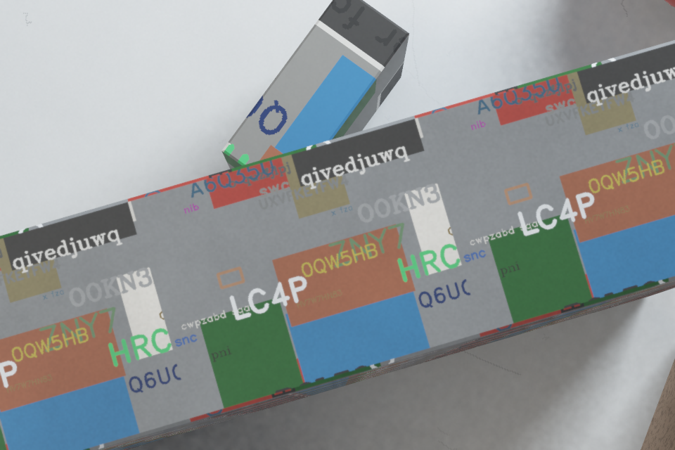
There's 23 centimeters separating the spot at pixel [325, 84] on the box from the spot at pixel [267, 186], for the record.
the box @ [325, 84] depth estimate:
64.5 centimeters
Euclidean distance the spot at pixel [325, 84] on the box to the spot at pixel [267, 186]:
23 centimeters
